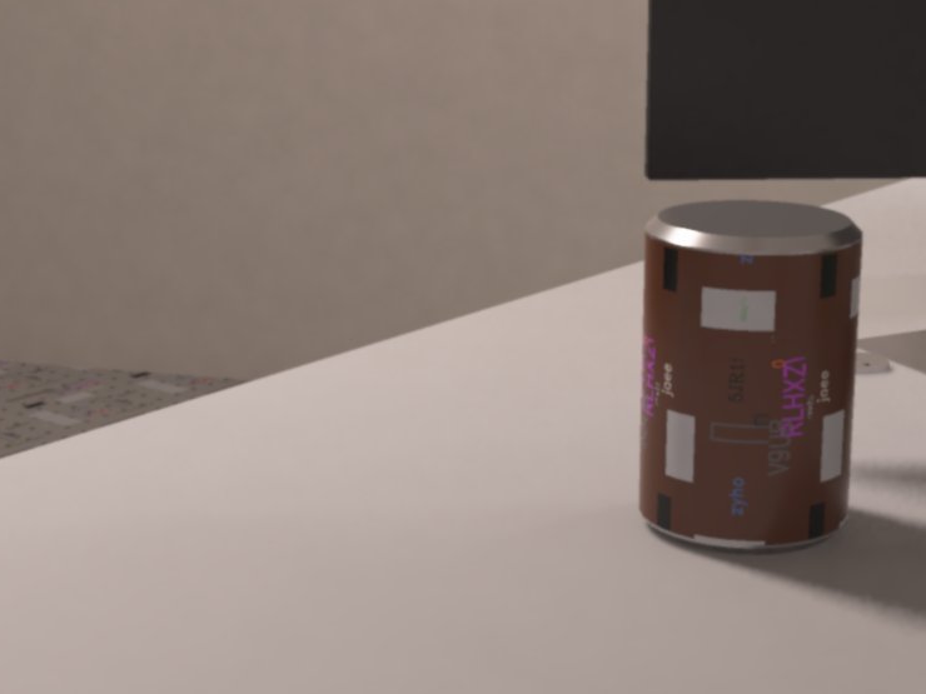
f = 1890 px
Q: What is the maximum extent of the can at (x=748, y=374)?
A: ~4.9 in
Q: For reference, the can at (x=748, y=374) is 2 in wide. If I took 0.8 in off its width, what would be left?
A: 1.2 in
